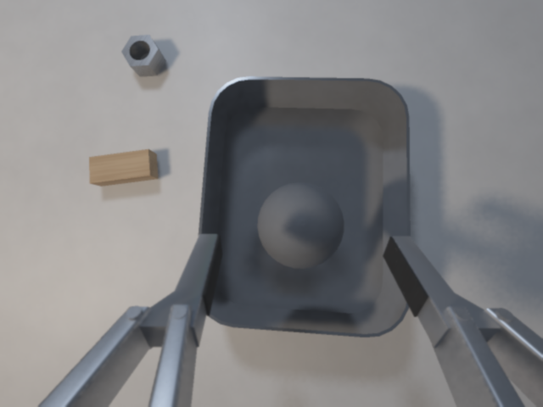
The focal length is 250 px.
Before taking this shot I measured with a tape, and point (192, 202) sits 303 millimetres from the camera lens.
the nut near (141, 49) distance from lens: 321 millimetres
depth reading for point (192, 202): 303 millimetres
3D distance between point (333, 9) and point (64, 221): 434 millimetres
